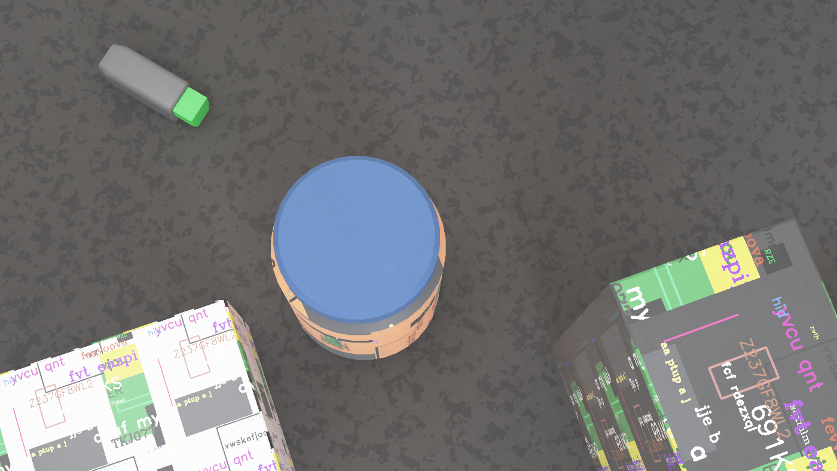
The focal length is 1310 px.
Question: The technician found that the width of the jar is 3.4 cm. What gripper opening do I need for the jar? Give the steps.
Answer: Actual span = 3.4 cm (from the question)
So the width is 3.4 cm.
